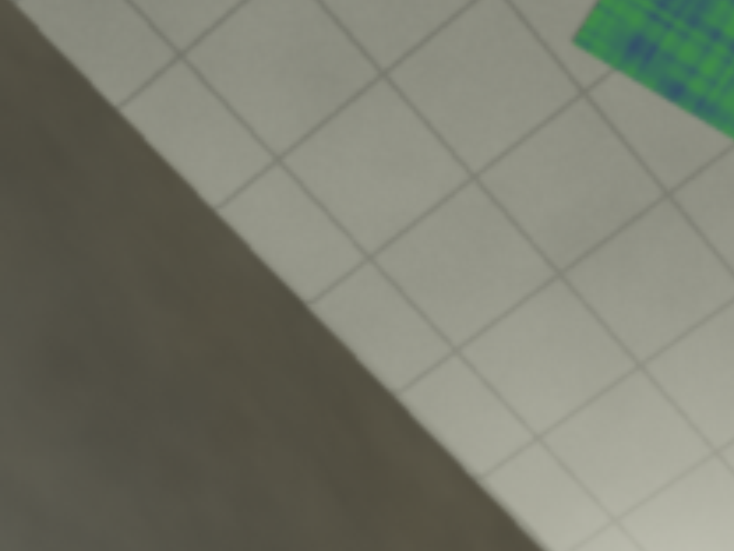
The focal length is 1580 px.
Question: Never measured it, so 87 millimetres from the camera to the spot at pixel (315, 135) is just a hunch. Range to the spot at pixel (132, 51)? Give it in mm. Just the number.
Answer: 232

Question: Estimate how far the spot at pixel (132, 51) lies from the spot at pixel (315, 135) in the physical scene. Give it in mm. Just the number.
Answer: 29

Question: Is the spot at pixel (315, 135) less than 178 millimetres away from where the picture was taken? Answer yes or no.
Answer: No.

